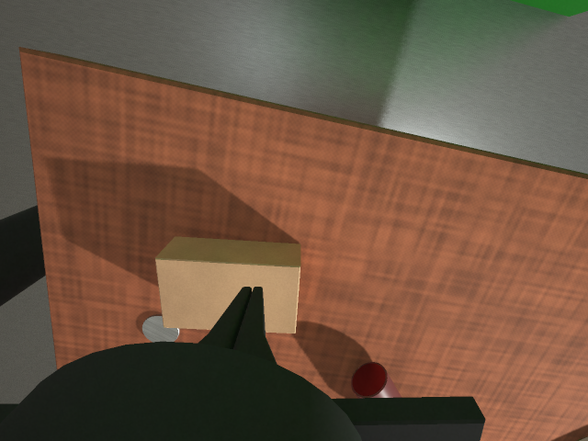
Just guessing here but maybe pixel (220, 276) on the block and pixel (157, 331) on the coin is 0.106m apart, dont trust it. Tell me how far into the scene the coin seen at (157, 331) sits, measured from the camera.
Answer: ~0.203m
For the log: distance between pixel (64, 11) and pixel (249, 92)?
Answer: ~0.47m
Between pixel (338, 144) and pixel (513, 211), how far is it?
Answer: ~0.108m
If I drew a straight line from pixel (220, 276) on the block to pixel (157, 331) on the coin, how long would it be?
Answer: ~0.081m
